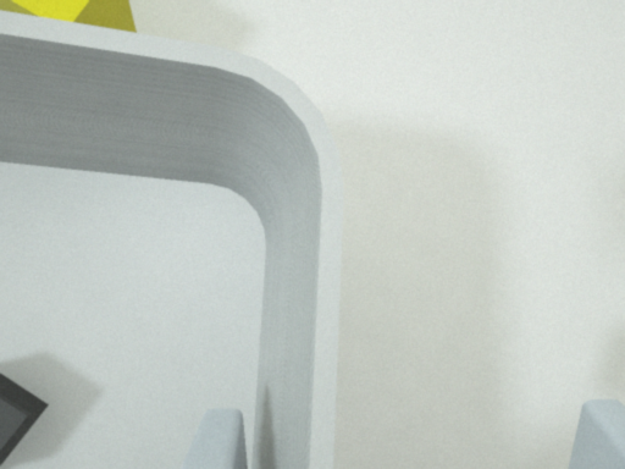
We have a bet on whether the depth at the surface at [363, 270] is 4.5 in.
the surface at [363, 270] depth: 6.5 in
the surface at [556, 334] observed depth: 7 in
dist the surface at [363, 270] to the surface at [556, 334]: 3.1 in
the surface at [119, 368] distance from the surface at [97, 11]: 4 in
